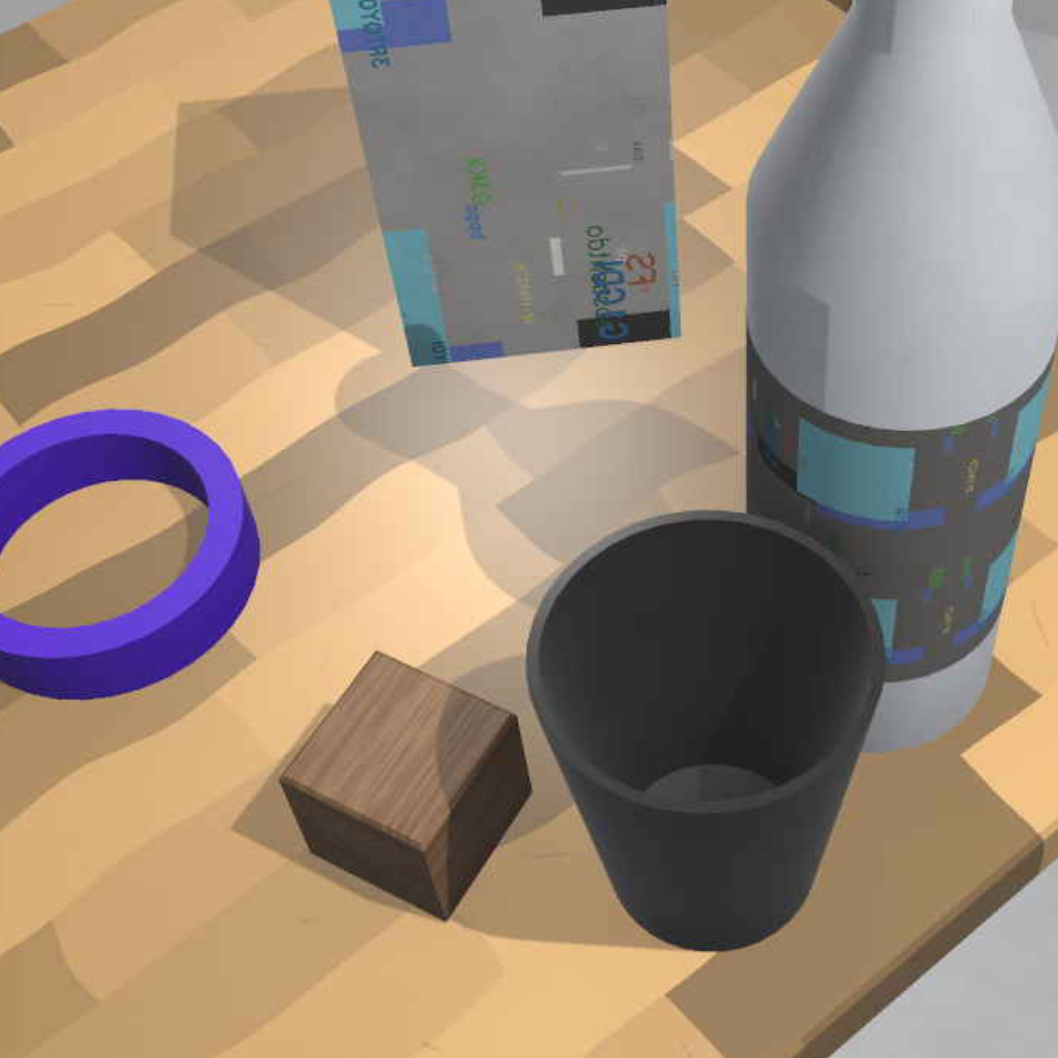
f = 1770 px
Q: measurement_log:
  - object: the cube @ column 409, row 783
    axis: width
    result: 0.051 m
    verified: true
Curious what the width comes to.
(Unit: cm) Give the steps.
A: True size ≈ 5.1 cm (as stated)
So the width is 5.1 cm.
